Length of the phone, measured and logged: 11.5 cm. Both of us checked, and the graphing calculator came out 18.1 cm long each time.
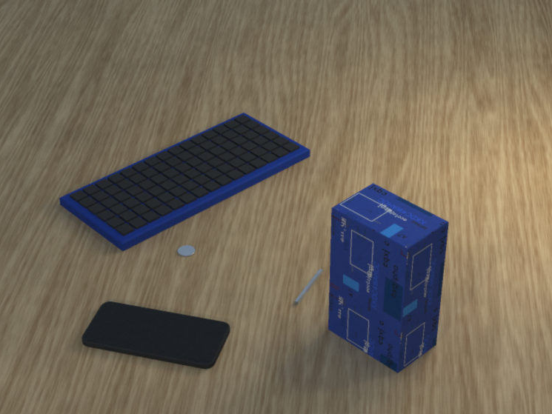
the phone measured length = 11.5 cm
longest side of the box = 13.5 cm
